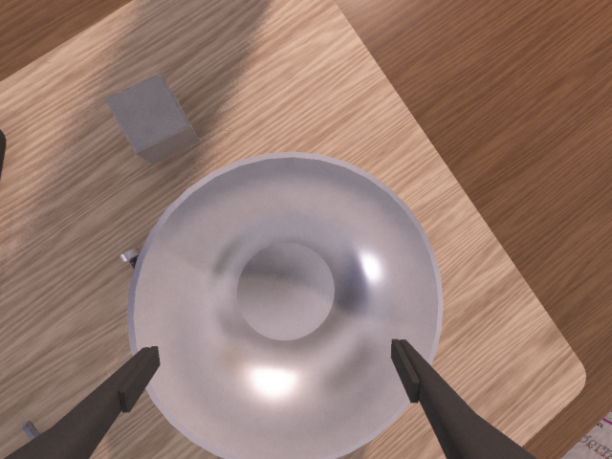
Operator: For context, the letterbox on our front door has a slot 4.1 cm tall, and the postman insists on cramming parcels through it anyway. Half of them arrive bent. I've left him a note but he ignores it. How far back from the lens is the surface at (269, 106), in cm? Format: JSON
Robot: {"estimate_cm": 23.2}
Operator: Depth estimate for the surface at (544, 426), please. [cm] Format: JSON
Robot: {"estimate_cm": 26.2}
